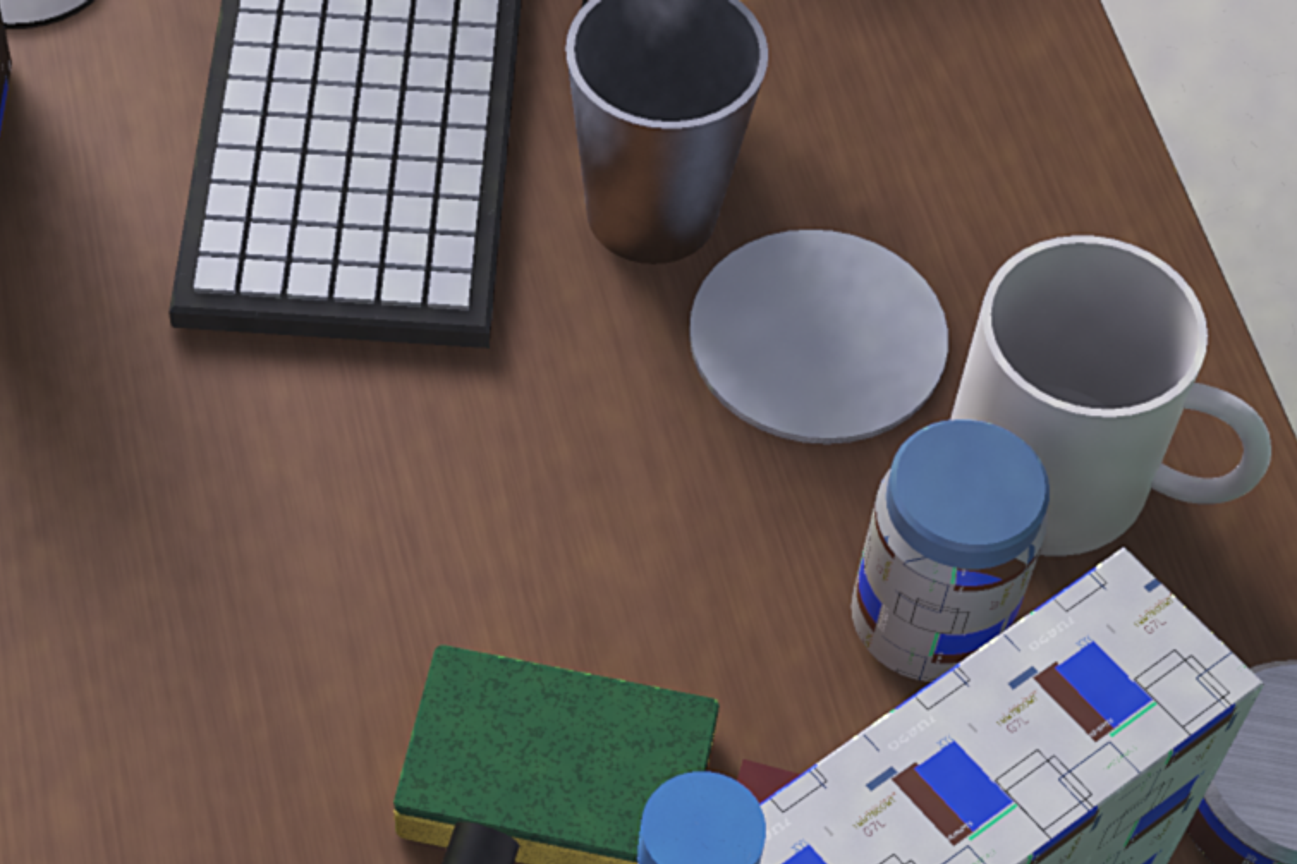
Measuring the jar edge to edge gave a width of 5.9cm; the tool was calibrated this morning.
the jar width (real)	5.9cm
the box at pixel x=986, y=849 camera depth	74.4cm
